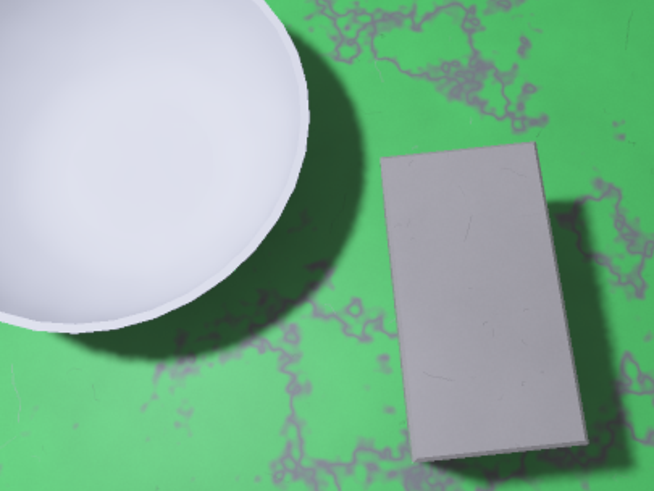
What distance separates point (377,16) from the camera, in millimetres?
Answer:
297
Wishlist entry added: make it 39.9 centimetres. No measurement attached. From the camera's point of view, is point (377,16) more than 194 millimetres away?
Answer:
yes
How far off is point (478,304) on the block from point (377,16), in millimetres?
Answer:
156
